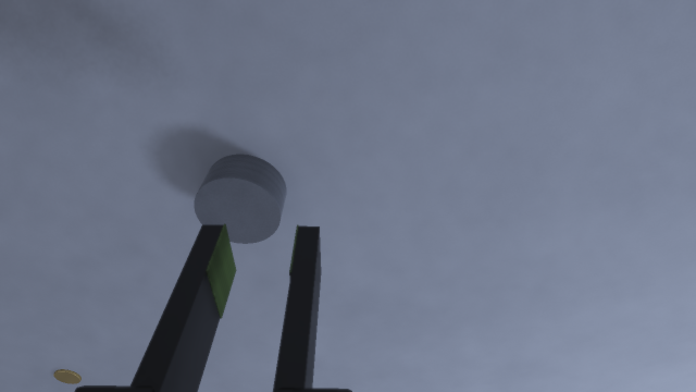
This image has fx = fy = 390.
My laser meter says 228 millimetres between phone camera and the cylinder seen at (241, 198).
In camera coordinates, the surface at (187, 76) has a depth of 210 millimetres.
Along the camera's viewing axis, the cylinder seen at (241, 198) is 228 millimetres out.
